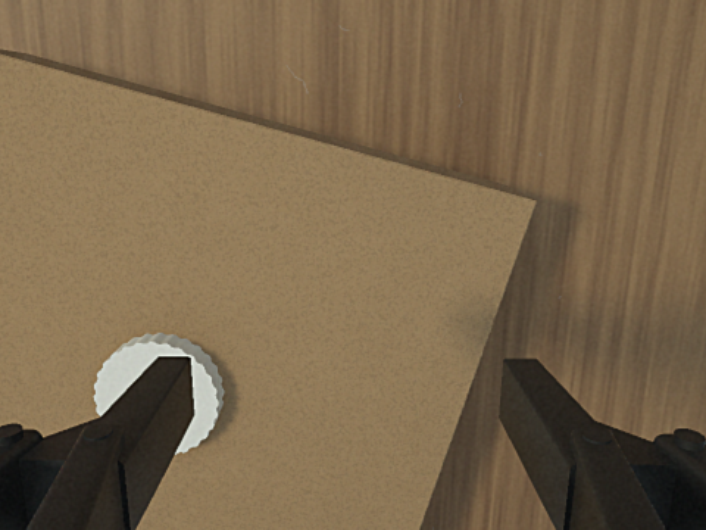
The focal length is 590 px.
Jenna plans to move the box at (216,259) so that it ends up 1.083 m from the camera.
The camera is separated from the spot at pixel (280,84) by 0.298 m.
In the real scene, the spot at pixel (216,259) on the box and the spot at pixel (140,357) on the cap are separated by 0.056 m, point to point.
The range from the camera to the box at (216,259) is 0.262 m.
